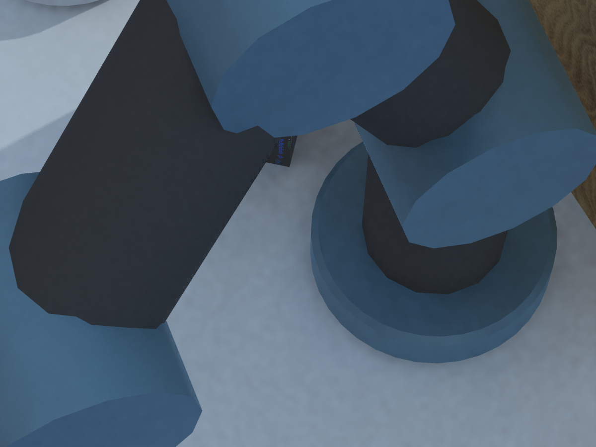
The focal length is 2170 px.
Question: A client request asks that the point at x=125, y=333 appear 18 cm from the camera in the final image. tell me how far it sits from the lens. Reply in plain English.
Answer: About 96.8 cm.

